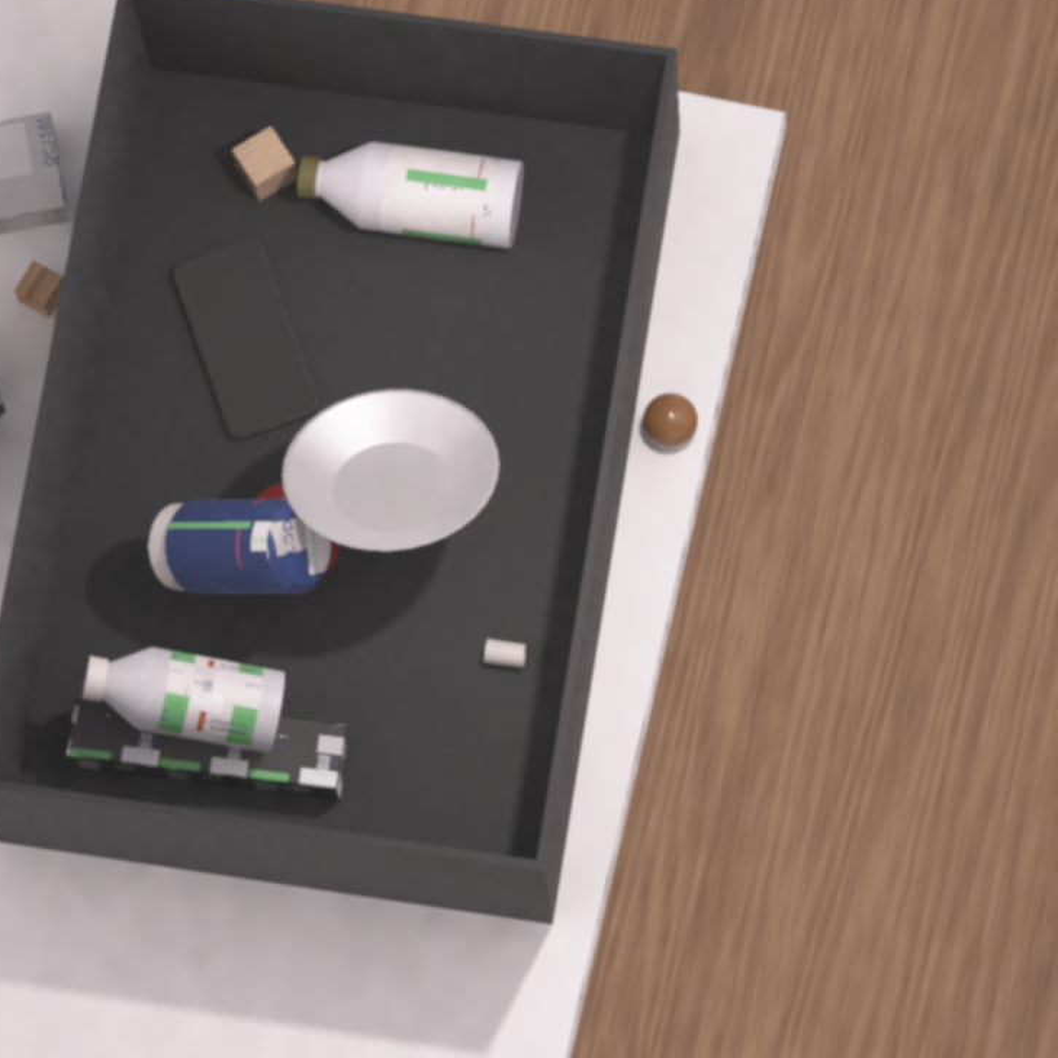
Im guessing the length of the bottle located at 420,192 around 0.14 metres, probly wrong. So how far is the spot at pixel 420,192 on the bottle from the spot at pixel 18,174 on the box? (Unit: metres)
roughly 0.3 metres

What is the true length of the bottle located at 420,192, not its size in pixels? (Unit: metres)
roughly 0.16 metres

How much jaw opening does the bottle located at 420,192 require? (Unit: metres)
roughly 0.06 metres

